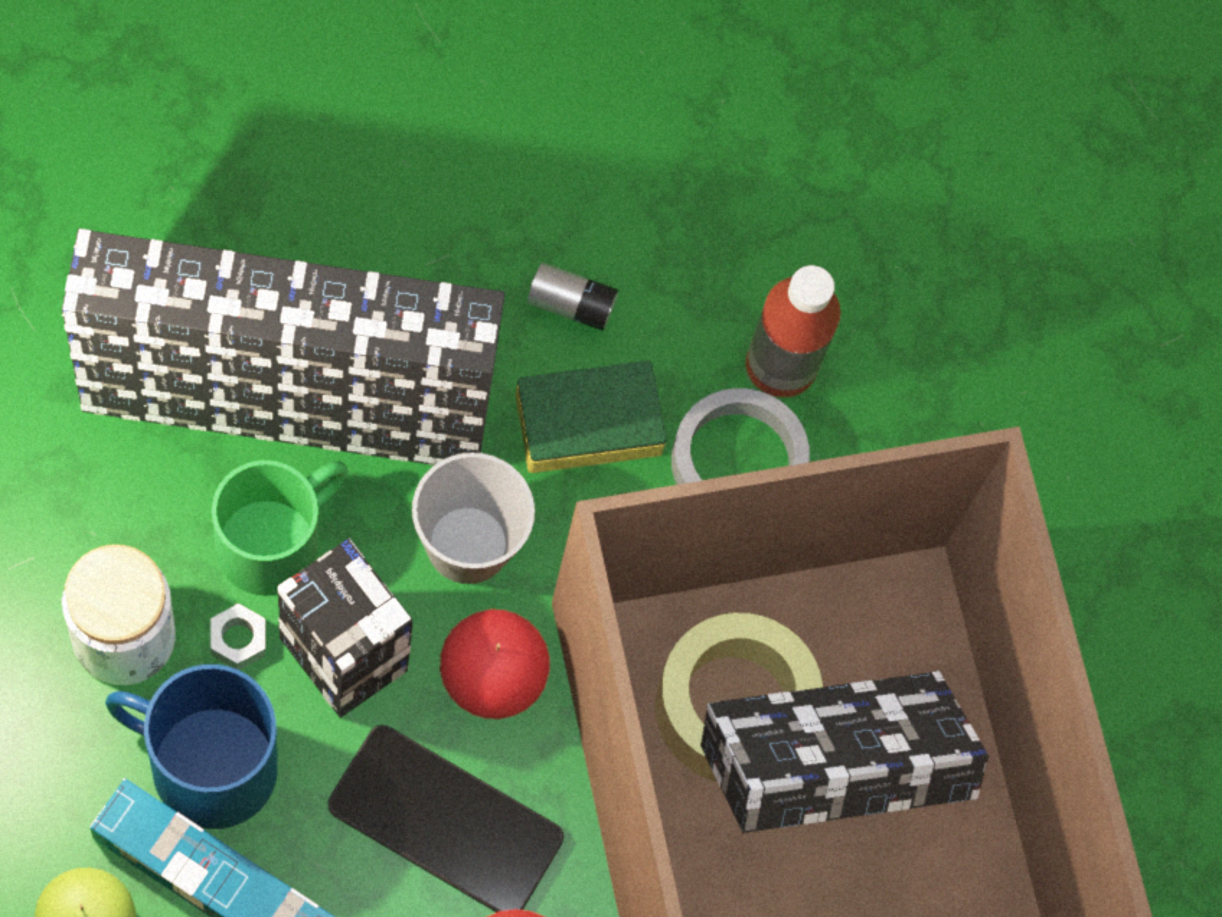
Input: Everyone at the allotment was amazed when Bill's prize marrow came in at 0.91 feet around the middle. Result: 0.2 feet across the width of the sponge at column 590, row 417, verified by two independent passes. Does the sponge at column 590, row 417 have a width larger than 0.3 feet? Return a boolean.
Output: false
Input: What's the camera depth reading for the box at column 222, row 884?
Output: about 5.9 feet
